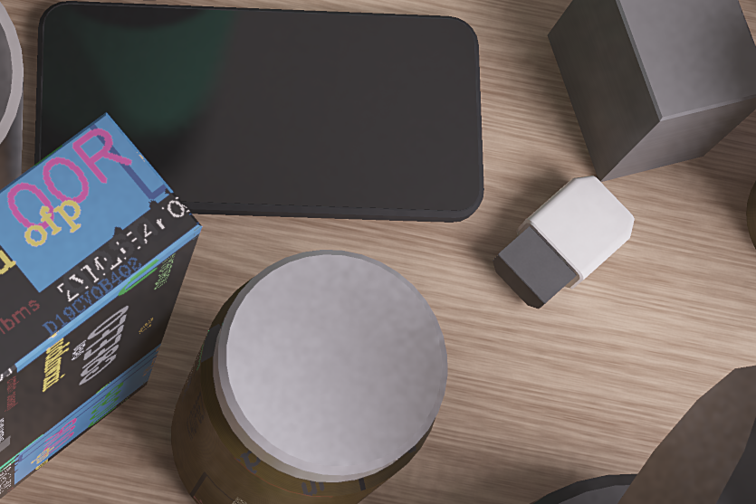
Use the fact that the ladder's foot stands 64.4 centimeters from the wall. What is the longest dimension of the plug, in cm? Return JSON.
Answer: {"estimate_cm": 4.5}
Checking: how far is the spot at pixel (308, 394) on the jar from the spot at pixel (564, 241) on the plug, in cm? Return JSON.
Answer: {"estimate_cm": 15.9}
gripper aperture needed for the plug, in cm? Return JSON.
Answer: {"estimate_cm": 2.6}
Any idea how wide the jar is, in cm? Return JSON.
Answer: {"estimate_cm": 6.4}
